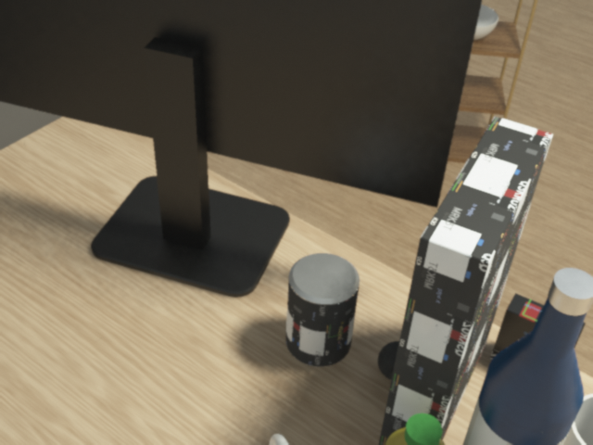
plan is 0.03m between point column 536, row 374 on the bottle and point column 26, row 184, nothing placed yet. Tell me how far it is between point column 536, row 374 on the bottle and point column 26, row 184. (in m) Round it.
0.75
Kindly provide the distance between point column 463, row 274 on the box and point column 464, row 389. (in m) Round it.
0.28
